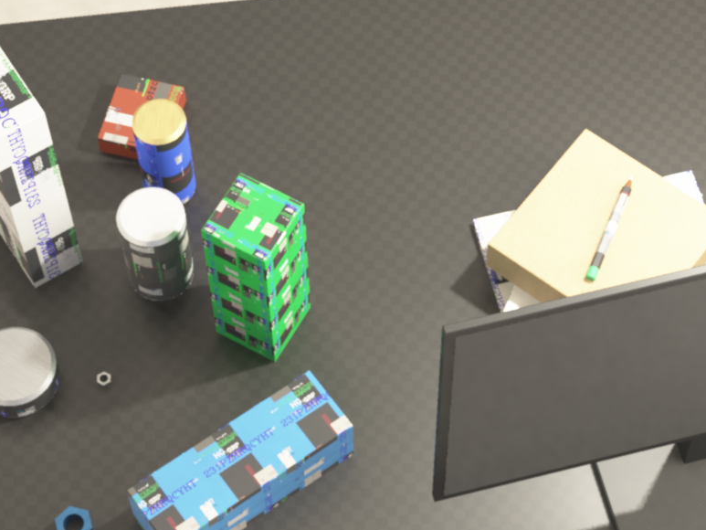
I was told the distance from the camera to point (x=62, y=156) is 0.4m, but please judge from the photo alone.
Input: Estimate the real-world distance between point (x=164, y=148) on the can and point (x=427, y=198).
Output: 0.3m
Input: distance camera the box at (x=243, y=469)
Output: 2m
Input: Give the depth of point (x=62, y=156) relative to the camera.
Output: 2.2m
